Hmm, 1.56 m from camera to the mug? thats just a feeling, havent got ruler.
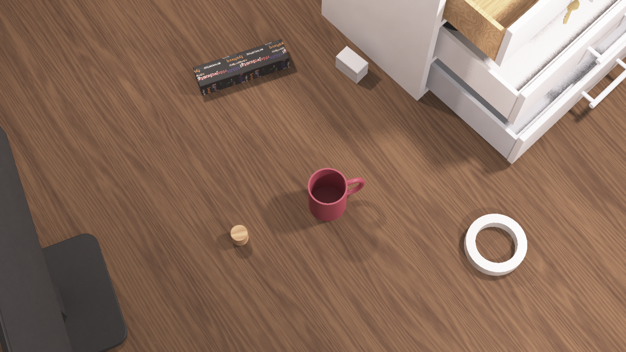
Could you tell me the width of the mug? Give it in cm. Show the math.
Depth ≈ 157.3 cm
Edges: (311, 176), (345, 203)
Size in pixels = √((345 − 311)² + (203 − 176)²) = 43 px
Focal length ≈ 880 px
Real size = depth × size in pixels / focal length = 157.3 × 43 / 880 = 7.7 cm
